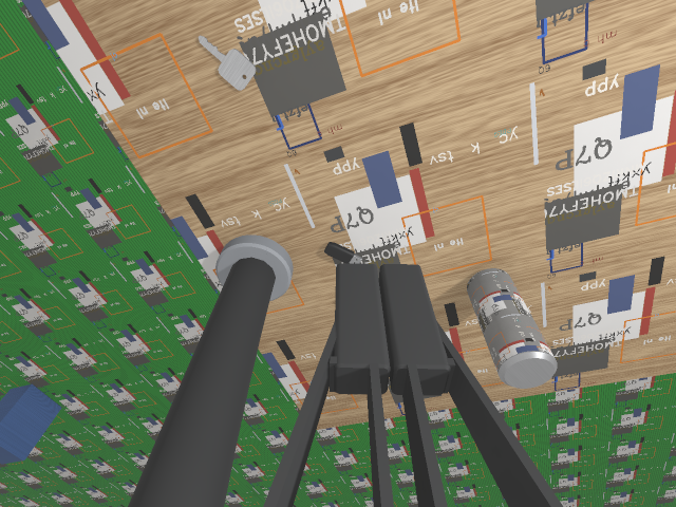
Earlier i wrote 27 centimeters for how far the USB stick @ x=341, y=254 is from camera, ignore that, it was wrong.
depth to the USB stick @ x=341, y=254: 43.5 centimeters
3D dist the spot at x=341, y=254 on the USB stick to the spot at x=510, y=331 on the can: 19.3 centimeters
